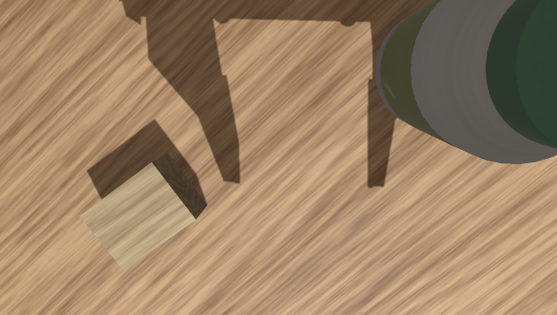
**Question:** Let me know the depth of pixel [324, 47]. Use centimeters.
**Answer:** 18.4 cm.

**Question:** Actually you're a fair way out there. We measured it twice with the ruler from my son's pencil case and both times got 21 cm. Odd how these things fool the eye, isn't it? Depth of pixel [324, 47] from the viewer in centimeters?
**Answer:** 21 cm.

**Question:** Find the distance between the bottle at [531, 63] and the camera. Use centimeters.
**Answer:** 8.5 cm.

